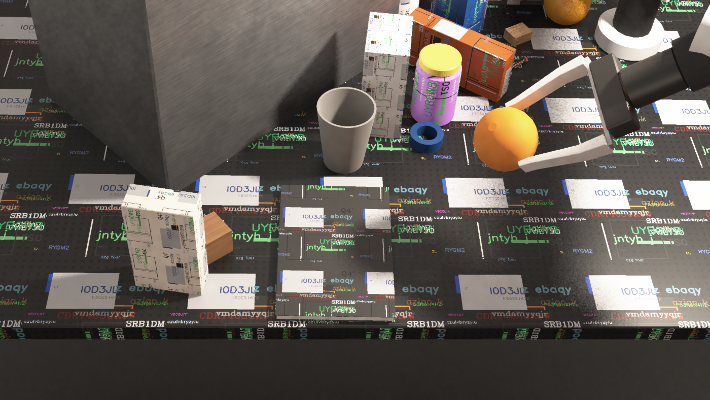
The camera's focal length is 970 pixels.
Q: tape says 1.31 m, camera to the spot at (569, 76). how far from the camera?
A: 1.31 m
